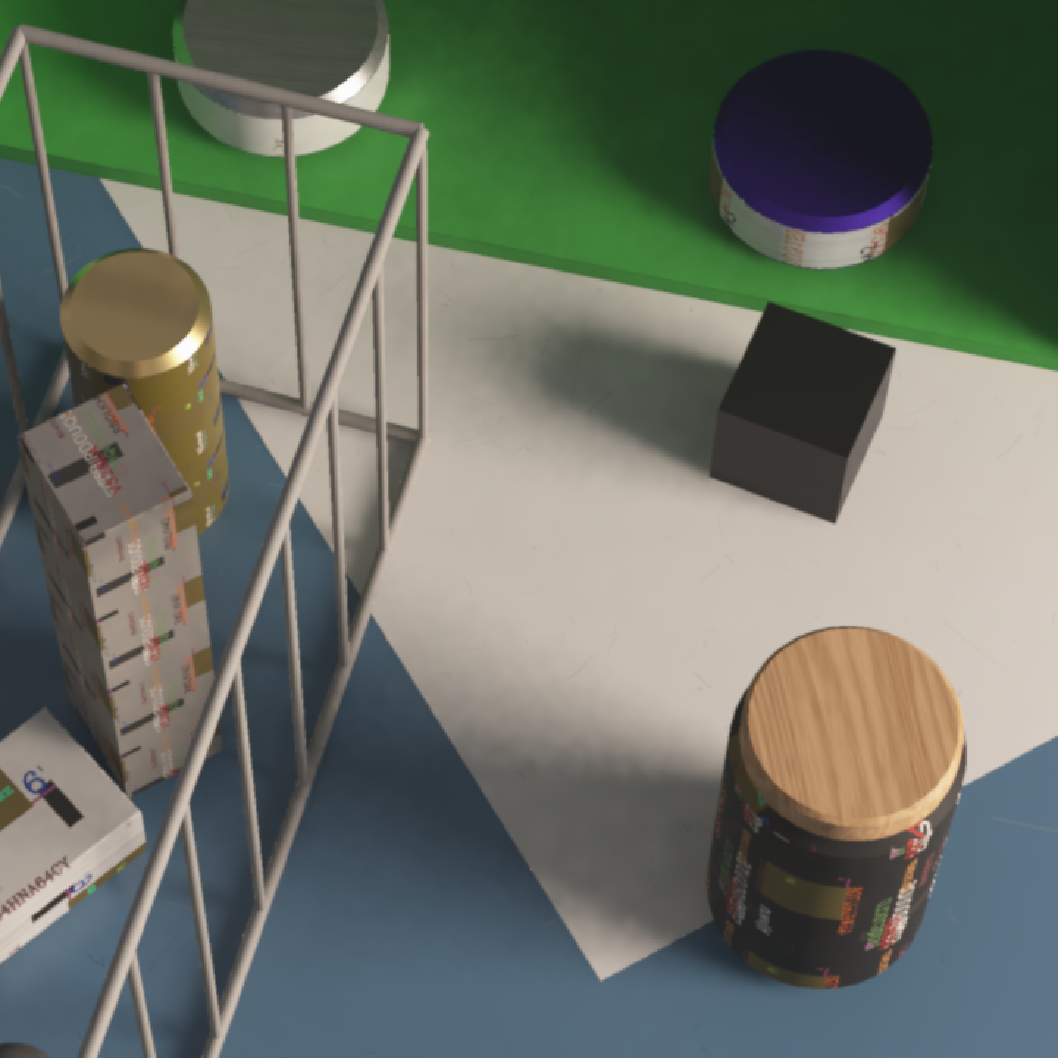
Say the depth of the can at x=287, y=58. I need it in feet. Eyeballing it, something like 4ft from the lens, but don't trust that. 4.8ft
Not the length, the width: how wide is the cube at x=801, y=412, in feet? 0.2ft
